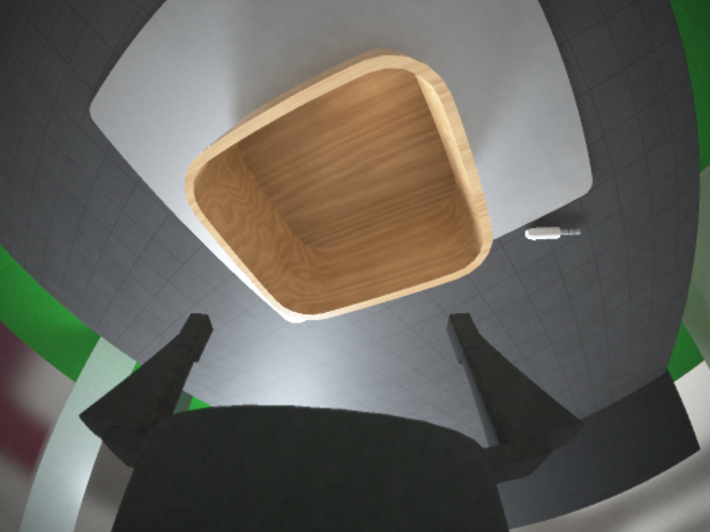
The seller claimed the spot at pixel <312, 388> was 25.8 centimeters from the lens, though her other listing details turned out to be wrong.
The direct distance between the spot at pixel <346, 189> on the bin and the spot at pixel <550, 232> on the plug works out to 20.8 centimeters.
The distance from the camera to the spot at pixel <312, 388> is 51.8 centimeters.
